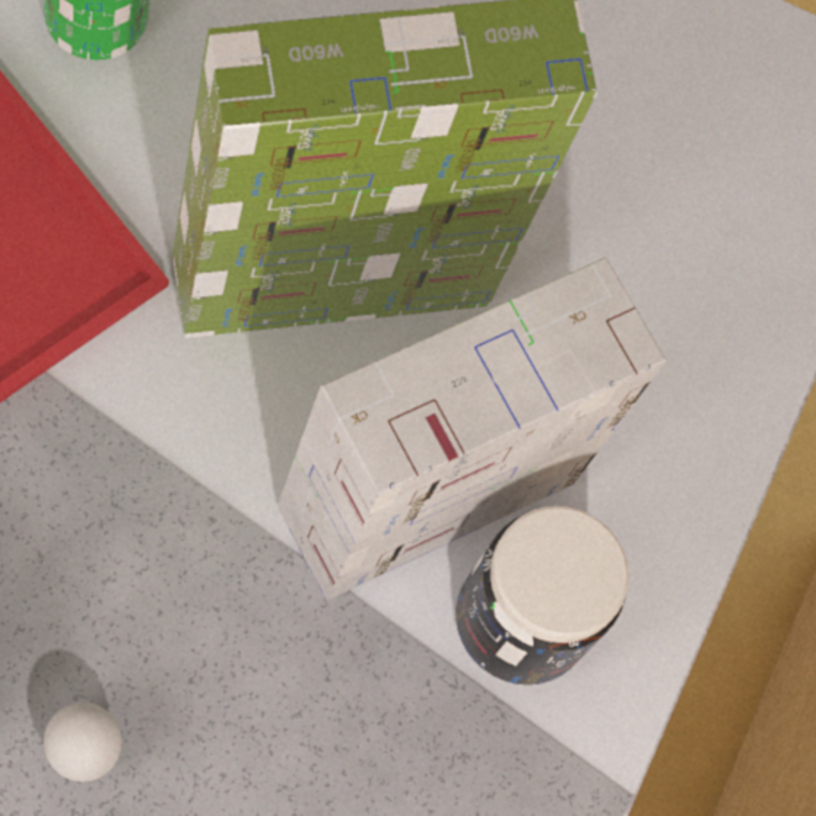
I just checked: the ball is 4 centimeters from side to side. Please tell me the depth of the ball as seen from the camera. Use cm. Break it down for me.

True span ~ 4.0 cm (from the question)
Edge pixels: (44, 741), (120, 741)
Span in the image = 120 - 44 = 76 px
Focal length ~ 2470 px
Depth = focal length * true span / span in the image = 2470 * 4.0 / 76 = 130.0 cm
